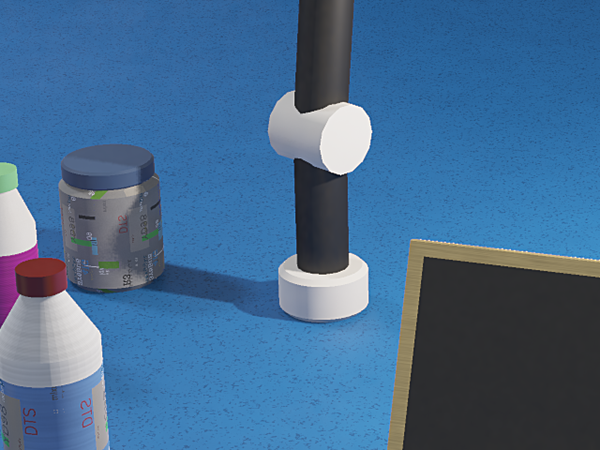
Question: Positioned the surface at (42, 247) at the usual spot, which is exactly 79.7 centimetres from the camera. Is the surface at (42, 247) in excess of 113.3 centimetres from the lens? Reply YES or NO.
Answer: NO

